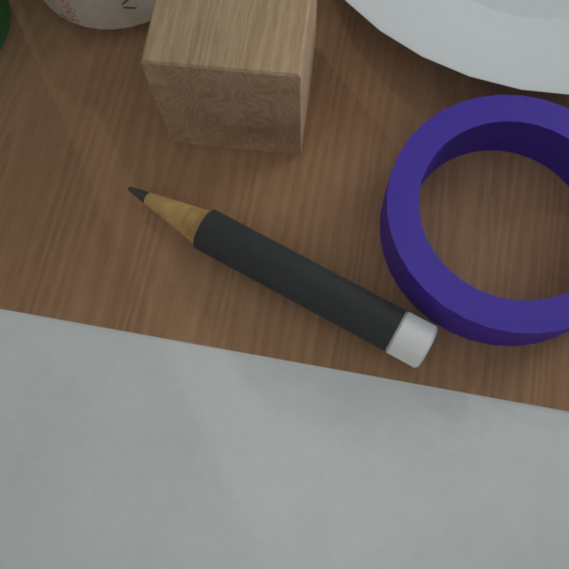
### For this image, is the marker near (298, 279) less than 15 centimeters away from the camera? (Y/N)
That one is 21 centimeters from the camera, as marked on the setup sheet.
N

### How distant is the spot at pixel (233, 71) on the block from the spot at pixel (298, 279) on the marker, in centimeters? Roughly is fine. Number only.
7

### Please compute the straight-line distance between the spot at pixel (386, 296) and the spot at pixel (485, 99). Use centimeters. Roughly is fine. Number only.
8

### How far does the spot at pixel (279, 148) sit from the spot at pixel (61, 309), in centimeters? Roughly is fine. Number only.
10

